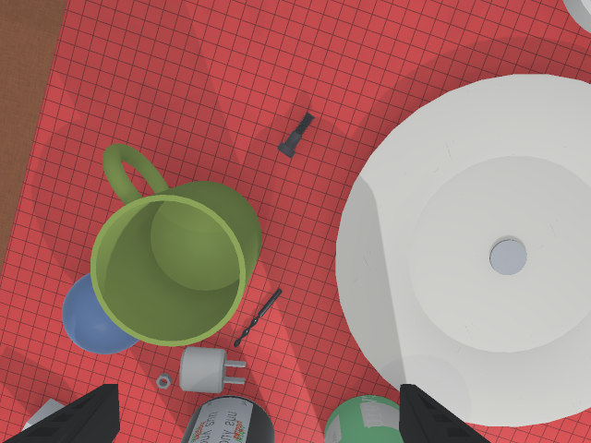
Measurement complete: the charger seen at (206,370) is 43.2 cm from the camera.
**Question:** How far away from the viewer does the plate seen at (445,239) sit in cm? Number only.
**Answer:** 43.4

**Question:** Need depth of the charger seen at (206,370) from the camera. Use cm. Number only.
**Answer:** 43.2

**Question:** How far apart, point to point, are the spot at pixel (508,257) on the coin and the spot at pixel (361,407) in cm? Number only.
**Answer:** 18.8

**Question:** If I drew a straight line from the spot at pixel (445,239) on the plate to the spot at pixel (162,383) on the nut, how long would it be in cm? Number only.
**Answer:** 29.8

